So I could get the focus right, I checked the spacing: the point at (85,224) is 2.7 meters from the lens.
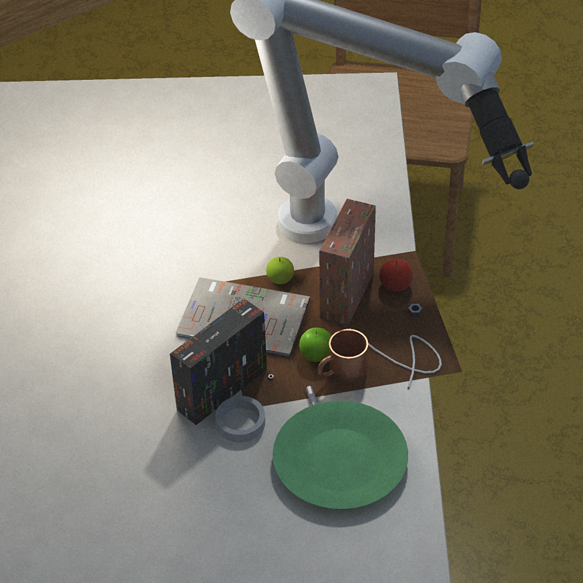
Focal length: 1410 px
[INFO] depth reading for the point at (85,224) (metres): 2.7
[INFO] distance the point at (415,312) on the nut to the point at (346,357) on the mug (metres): 0.21
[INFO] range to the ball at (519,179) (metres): 2.35
